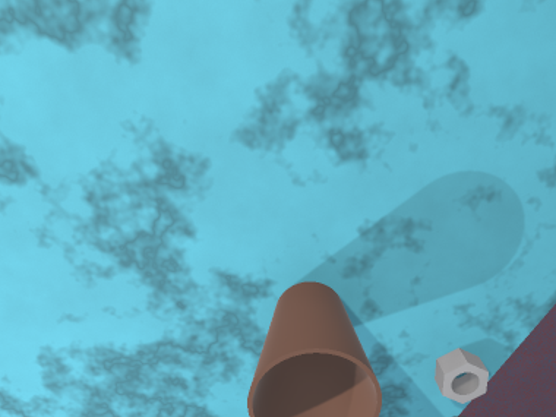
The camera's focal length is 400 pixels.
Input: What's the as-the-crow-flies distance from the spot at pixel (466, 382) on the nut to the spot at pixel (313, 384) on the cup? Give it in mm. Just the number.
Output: 151
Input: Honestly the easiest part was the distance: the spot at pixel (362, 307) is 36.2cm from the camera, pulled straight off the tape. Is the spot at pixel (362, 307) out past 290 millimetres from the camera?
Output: yes
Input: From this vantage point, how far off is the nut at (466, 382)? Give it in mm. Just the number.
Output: 374
